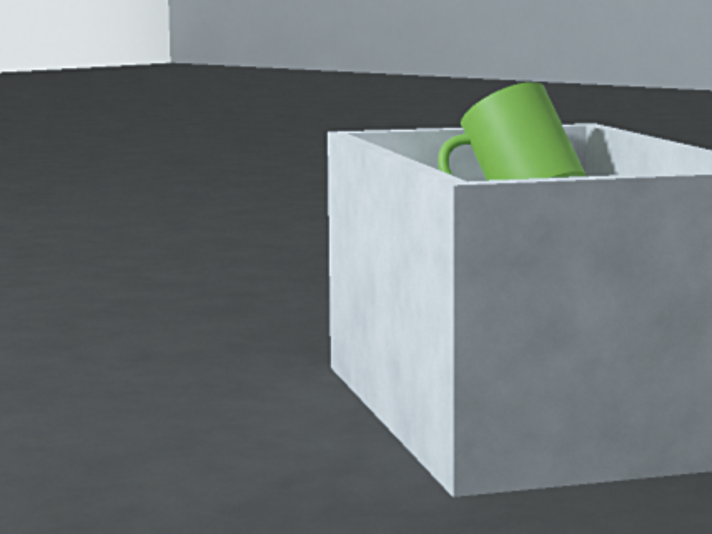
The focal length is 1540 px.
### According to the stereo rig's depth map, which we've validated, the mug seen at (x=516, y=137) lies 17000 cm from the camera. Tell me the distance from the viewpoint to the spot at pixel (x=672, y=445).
111.1 cm

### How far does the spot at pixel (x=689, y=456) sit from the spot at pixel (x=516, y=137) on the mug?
34.7 cm

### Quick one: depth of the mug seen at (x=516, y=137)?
I think there's been a mix-up: it looks like 133.3 cm, not 17000 cm.

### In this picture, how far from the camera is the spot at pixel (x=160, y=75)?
577.9 cm

